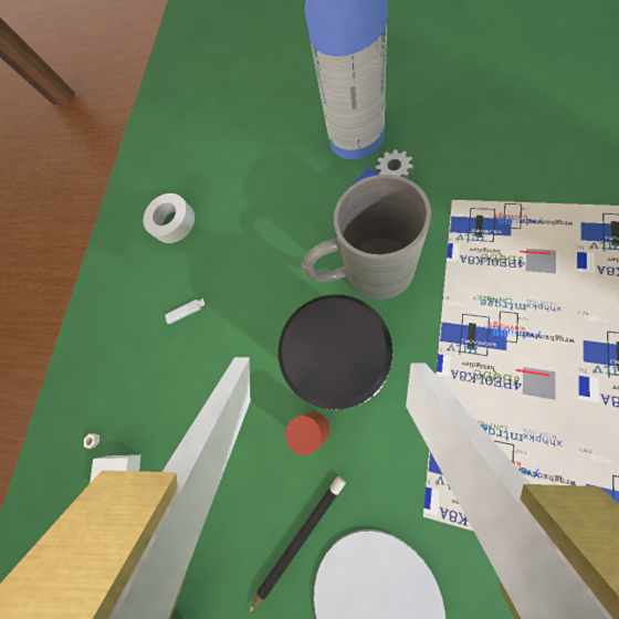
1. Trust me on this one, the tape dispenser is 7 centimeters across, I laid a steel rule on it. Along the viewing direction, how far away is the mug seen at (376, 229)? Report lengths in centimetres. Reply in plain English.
Roughly 30.1 centimetres.
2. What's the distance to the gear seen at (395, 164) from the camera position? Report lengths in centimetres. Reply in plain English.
Roughly 33.2 centimetres from the viewpoint.
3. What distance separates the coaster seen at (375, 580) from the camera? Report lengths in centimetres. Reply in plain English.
24.2 centimetres.
